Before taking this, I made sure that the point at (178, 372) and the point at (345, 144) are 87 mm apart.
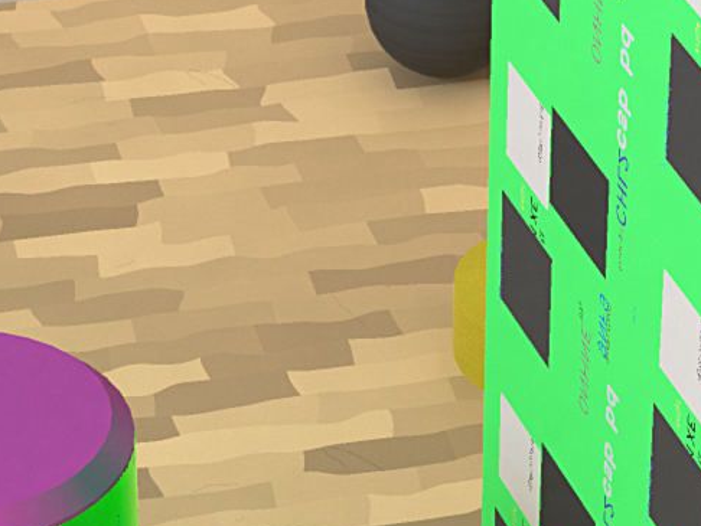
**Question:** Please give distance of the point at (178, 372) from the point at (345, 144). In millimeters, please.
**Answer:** 87 millimetres

